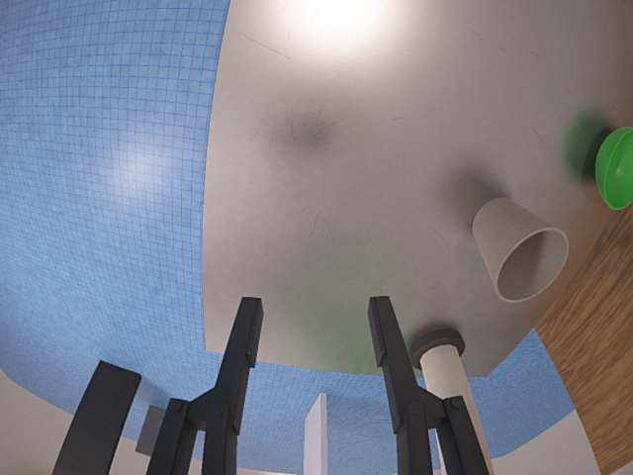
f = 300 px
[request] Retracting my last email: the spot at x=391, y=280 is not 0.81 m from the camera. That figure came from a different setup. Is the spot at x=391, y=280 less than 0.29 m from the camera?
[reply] no
